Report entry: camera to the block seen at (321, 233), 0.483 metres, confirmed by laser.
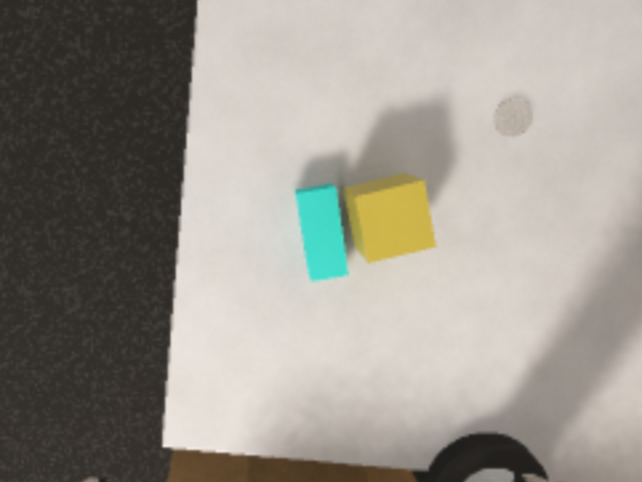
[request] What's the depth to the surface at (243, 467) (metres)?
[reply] 0.991
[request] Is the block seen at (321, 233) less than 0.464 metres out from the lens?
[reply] No
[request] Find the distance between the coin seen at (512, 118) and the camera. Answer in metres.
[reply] 0.506
